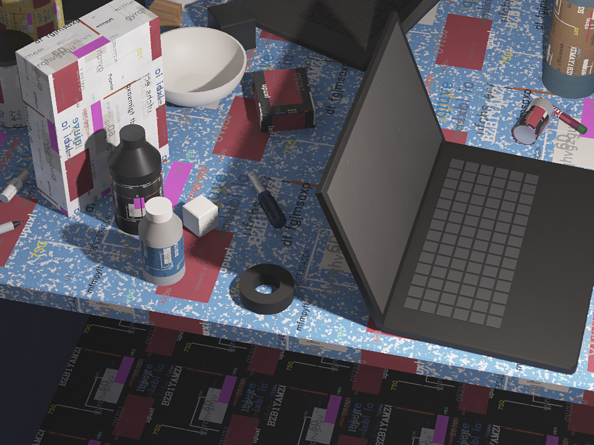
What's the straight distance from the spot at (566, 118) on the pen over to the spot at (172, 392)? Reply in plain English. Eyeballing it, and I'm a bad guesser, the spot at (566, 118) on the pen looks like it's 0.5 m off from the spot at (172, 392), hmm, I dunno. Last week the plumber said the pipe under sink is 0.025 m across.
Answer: roughly 1.14 m
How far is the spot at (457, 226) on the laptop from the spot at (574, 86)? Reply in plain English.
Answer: About 0.31 m, straight-line.
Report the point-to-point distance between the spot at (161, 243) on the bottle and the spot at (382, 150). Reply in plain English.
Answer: The distance is about 0.27 m.
